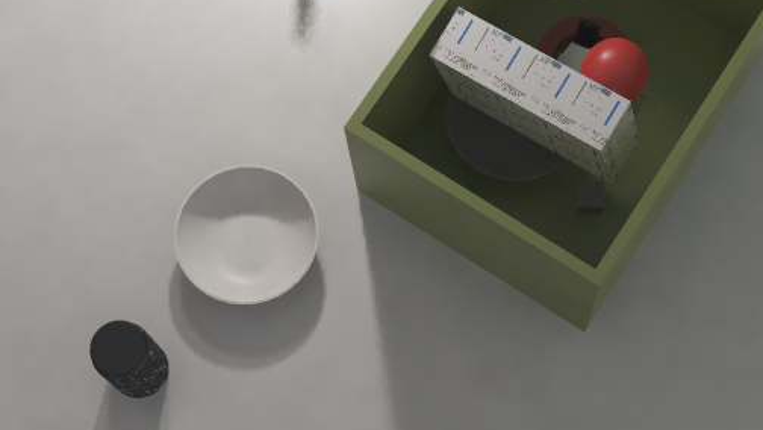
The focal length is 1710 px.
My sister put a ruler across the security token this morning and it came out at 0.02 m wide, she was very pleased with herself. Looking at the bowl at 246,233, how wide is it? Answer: 0.16 m
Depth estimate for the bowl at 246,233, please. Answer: 1.89 m
